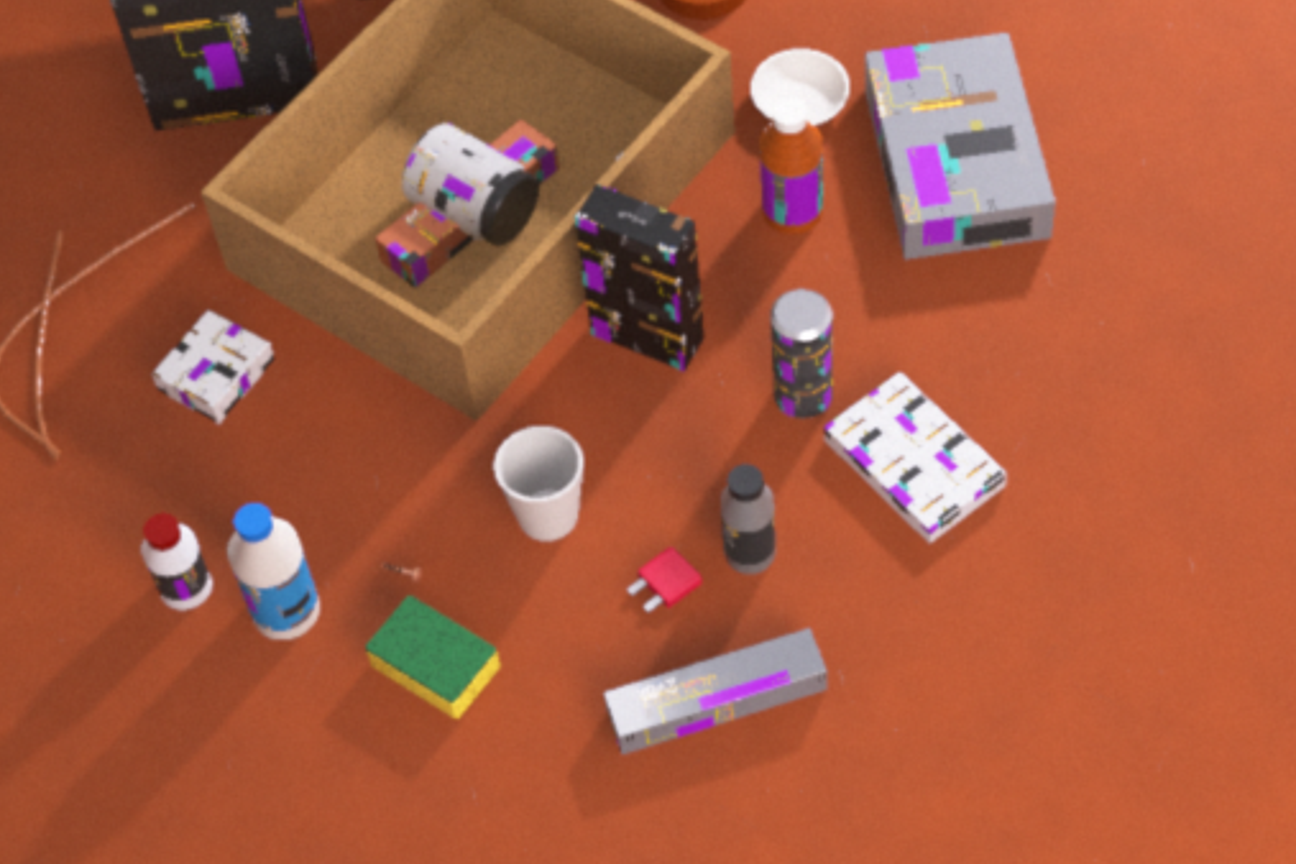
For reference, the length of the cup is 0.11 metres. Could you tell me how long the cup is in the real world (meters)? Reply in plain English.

0.11 m end to end.

